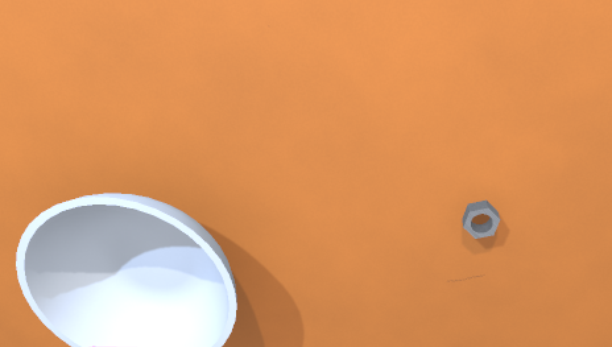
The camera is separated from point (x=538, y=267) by 21 cm.
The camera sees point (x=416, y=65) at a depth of 19 cm.
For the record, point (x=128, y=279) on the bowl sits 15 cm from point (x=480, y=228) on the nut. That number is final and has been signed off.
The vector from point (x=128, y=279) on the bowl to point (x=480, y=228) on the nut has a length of 15 cm.
